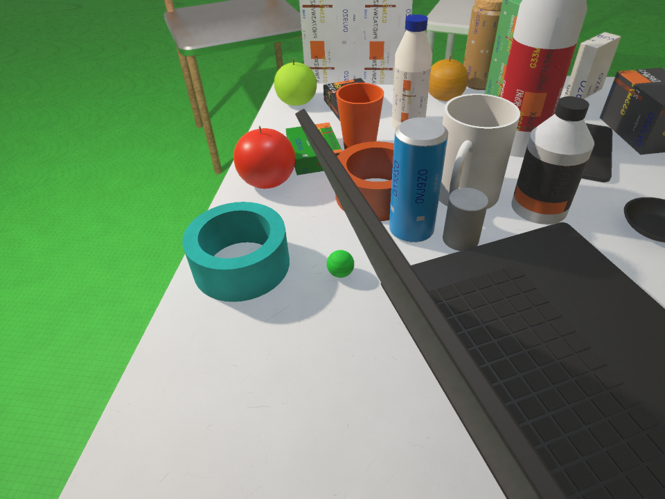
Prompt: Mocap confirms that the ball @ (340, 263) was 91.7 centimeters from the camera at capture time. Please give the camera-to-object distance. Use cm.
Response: 91.7 centimeters.

